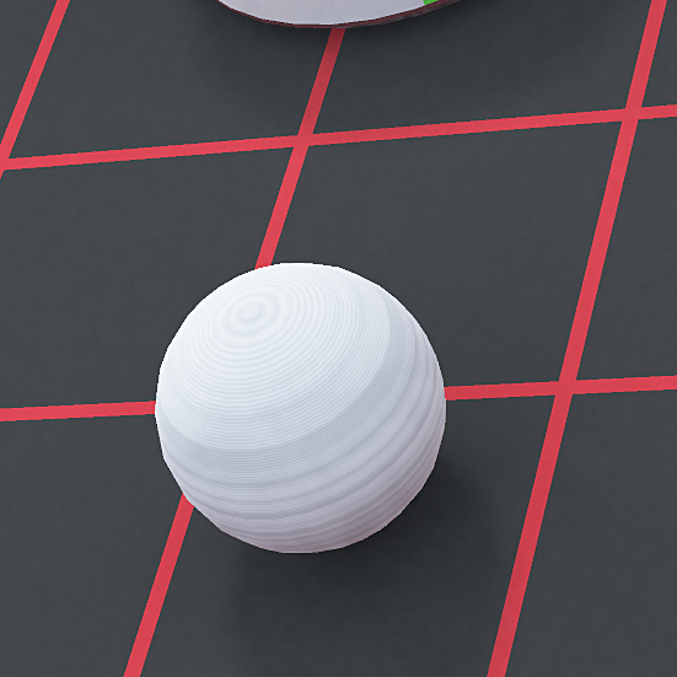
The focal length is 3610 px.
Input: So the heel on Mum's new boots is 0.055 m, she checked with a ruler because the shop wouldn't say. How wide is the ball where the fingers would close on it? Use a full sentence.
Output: Width-wise, the ball comes in at 0.042 m.
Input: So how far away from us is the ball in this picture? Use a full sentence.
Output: The camera depth at the ball is 0.511 m.
